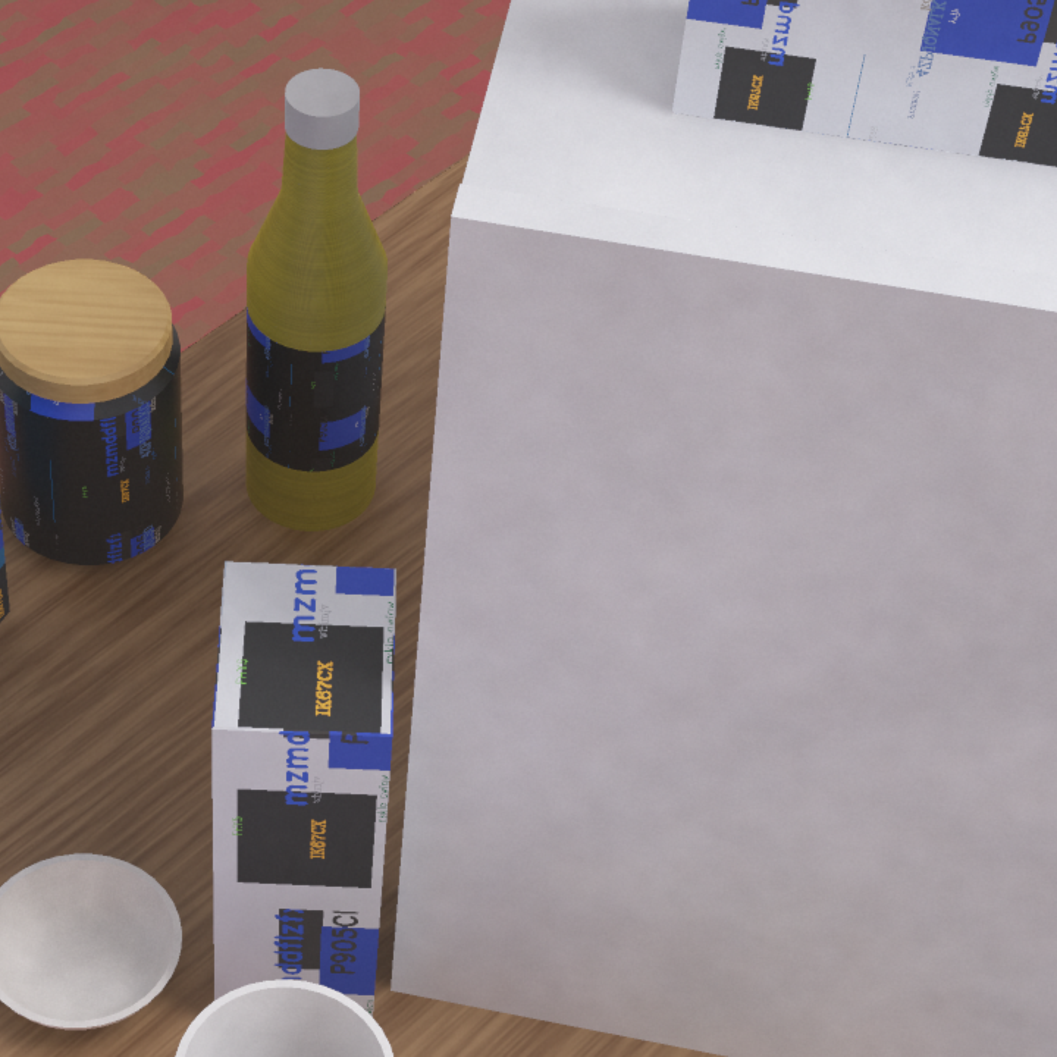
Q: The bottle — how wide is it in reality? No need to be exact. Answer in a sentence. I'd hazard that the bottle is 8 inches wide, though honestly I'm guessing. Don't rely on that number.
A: The bottle has a width of 2 inches.
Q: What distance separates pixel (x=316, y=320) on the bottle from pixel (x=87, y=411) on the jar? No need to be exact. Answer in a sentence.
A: A string stretched from pixel (x=316, y=320) on the bottle to pixel (x=87, y=411) on the jar would measure 4 inches.
